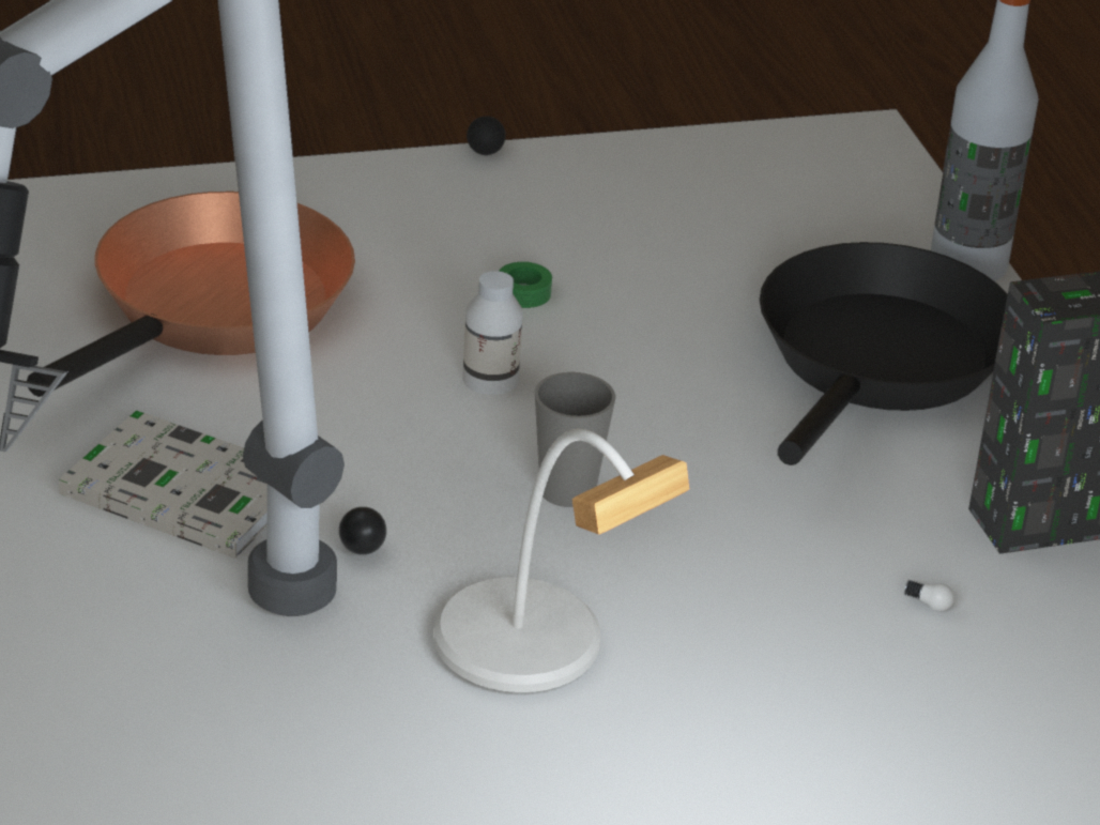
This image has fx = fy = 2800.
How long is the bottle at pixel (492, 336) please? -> 0.11 m.
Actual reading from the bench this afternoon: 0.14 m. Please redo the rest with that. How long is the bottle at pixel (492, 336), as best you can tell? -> 0.14 m.
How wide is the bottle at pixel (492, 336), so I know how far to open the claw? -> 0.06 m.
